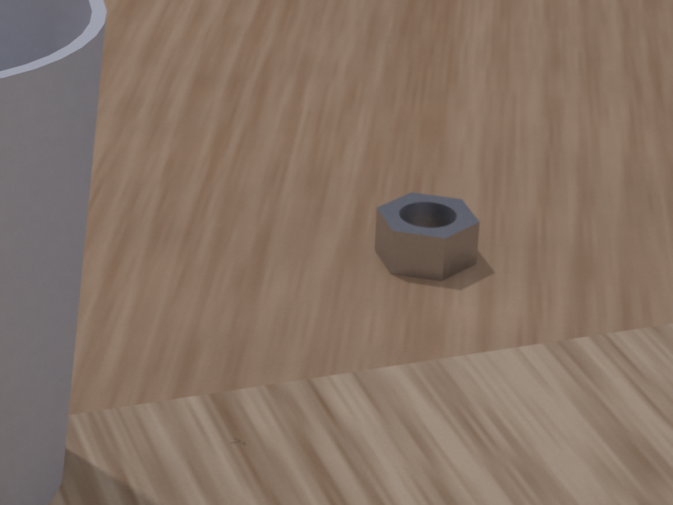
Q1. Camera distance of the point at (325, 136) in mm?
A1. 626

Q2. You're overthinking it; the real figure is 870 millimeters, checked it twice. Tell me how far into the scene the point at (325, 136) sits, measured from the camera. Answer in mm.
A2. 870

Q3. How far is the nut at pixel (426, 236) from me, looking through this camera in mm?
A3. 746

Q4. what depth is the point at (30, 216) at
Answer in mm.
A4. 542

